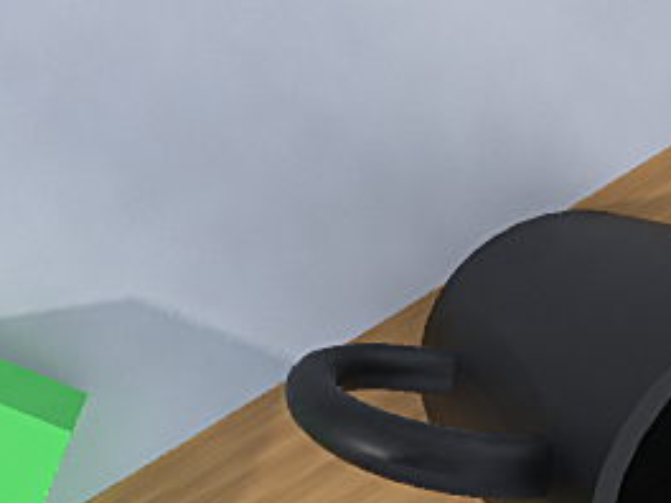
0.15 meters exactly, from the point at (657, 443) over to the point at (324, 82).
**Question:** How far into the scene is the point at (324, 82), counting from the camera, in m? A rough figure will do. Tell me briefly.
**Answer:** Depth: 0.28 meters.

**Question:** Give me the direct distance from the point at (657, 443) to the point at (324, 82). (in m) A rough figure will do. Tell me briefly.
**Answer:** It comes to 0.15 meters.

